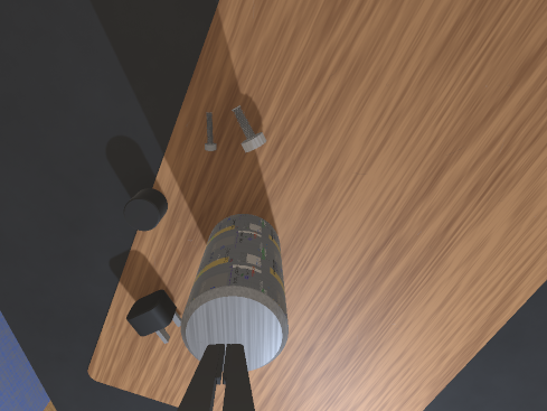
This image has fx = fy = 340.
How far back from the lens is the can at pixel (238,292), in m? That's 0.189m.
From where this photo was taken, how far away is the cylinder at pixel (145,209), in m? Its depth is about 0.269m.
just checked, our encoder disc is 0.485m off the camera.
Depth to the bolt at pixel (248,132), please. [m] I'd say 0.266m.
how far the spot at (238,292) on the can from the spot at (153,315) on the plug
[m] About 0.149m apart.
